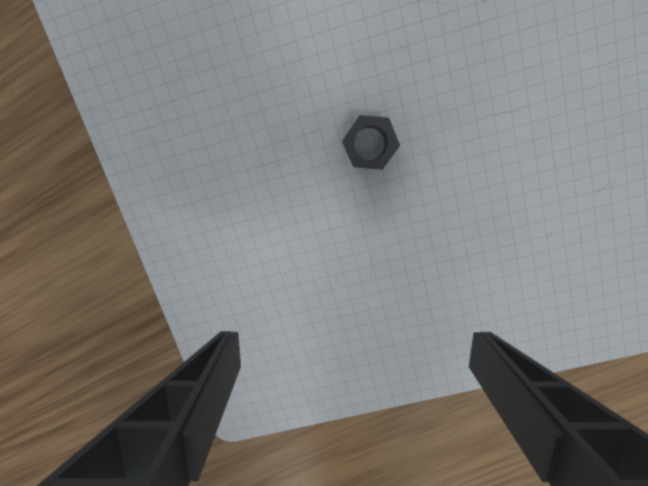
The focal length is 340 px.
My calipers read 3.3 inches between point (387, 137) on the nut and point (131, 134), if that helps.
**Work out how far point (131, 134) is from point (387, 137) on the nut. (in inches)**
It's 3.3 inches, as stated.

